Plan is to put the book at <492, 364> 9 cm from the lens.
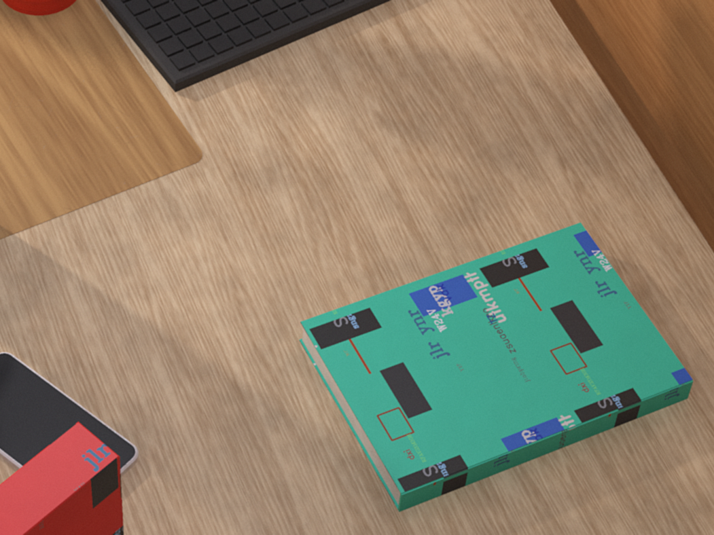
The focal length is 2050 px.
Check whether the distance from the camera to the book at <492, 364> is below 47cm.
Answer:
Nope
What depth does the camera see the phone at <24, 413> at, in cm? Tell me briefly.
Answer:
Close to 152cm.
